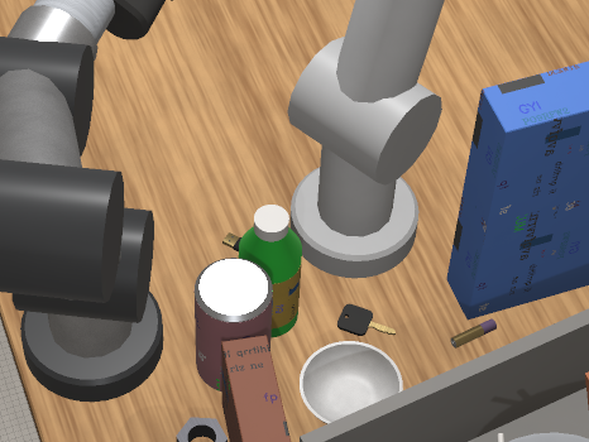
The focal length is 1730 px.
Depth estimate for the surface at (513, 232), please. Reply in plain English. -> Approximately 1.49 m.
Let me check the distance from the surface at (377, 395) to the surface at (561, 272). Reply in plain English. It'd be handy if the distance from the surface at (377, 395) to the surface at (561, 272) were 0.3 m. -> Looks like 0.21 m.
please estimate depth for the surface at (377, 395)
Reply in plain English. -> It's roughly 1.53 m from the lens.
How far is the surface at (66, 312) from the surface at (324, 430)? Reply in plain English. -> Around 0.24 m, point to point.
